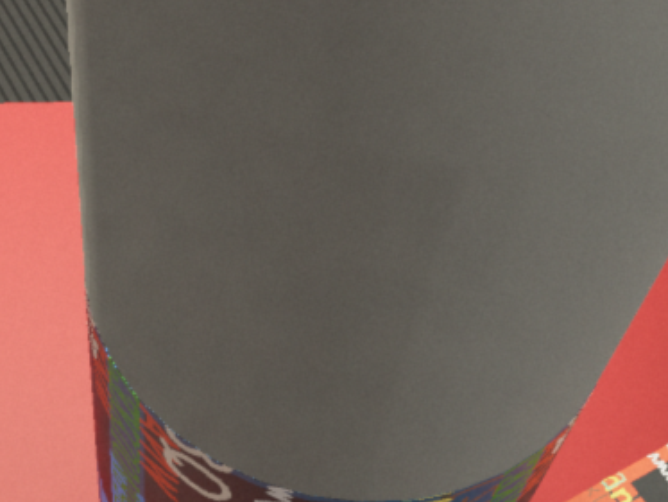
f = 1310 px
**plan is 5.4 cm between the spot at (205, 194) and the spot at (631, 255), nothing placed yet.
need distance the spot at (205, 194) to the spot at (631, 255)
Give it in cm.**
5.1 centimeters

